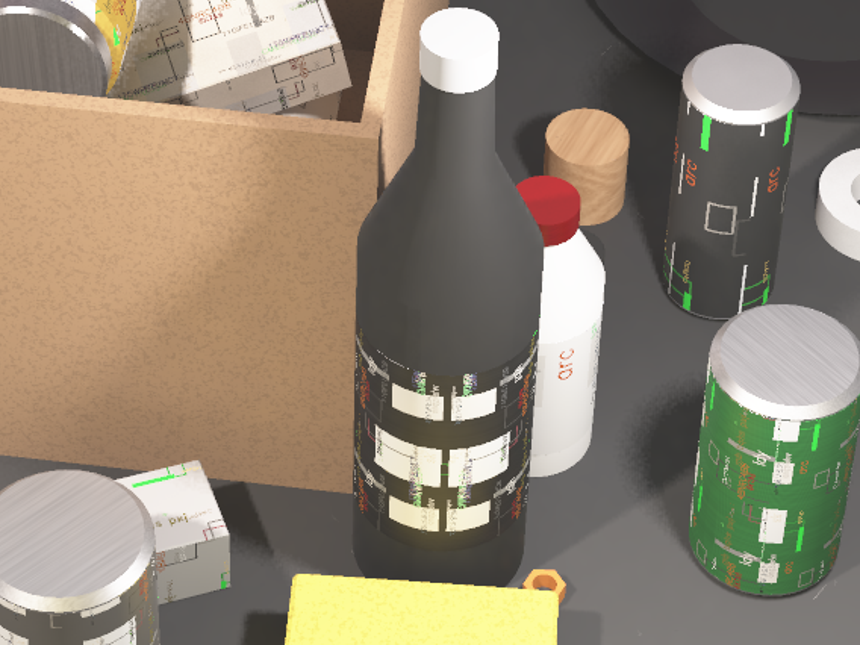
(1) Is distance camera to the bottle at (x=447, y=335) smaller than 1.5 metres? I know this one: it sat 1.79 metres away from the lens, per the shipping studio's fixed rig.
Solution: nope
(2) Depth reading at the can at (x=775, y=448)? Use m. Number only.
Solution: 1.86
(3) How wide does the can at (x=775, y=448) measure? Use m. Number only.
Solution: 0.09
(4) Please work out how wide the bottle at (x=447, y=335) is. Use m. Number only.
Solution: 0.1
